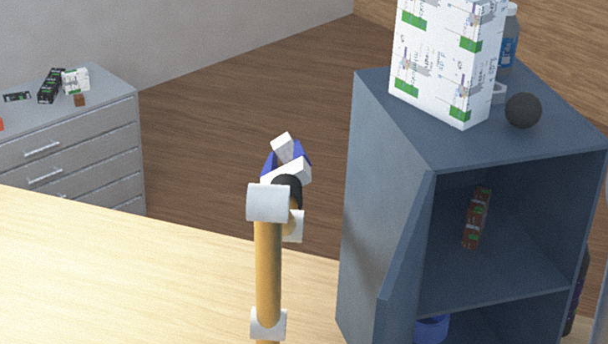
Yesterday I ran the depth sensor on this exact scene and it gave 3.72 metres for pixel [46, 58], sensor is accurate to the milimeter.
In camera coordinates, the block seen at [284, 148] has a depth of 1.82 metres.
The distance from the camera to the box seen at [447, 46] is 1.33 metres.
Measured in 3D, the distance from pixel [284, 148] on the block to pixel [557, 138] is 0.63 metres.
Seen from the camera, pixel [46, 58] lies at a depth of 3.72 metres.
